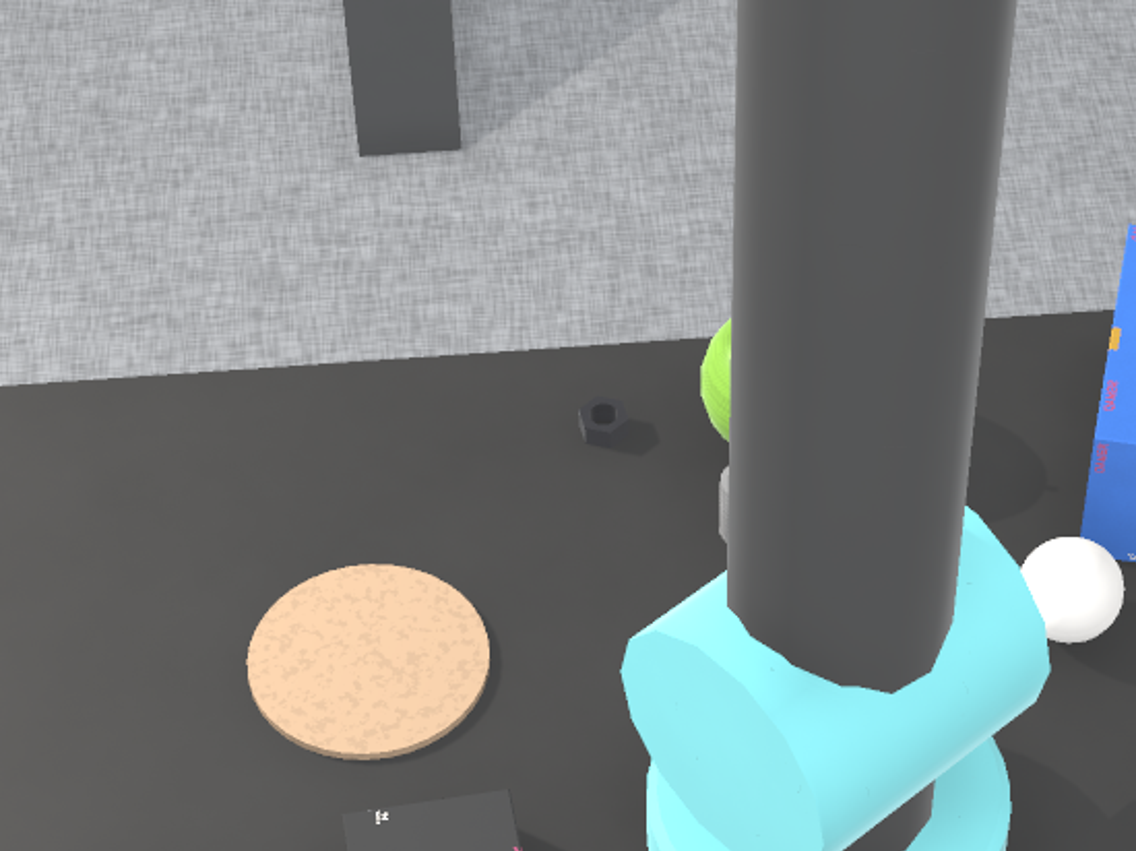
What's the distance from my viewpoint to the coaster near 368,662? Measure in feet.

4.4 feet

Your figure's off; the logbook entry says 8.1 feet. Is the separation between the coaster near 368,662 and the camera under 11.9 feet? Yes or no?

yes

